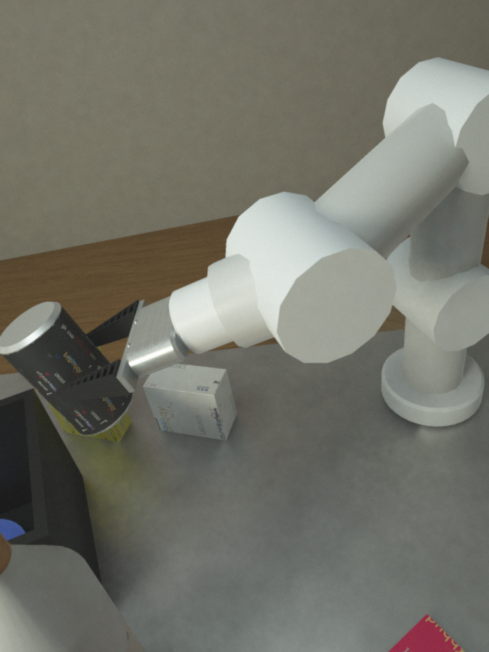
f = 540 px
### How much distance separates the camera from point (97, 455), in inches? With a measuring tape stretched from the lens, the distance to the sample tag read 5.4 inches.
Approx. 29.4 inches.

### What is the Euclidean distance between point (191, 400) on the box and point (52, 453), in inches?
Approx. 7.2 inches.

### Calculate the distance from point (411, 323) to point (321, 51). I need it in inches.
Approx. 90.6 inches.

